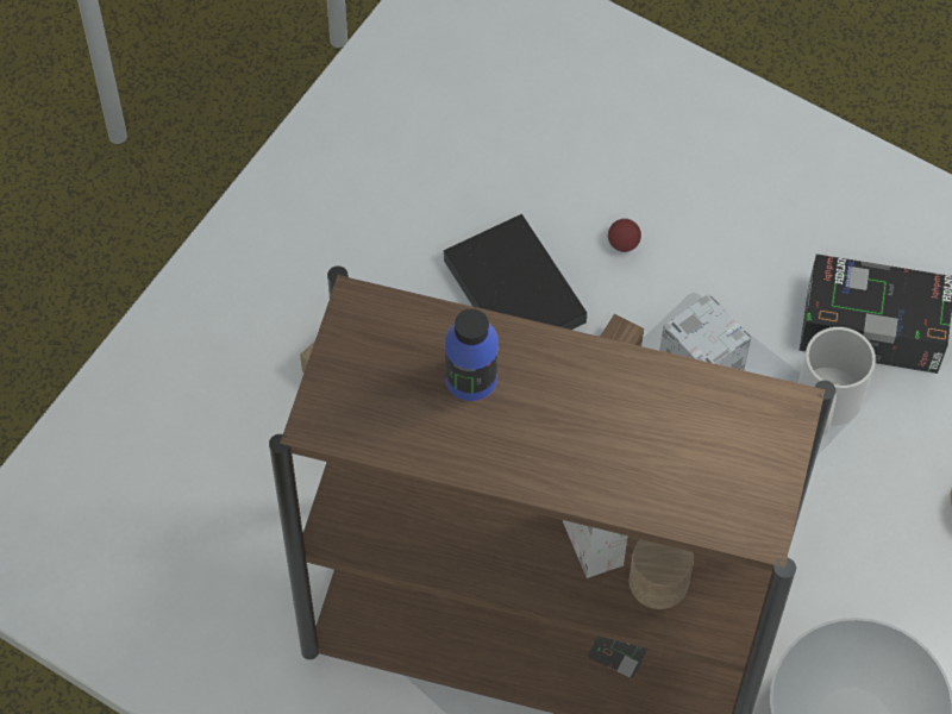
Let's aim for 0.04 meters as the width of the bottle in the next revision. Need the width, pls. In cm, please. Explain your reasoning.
Distance from the camera ~ 211.1 cm
Edge pixels: (445, 354), (496, 354)
Span in pixels = 496 - 445 = 51 px
Focal length ~ 2400 px
True span = distance from the camera * span in pixels / focal length = 211.1 * 51 / 2400 = 4.5 cm
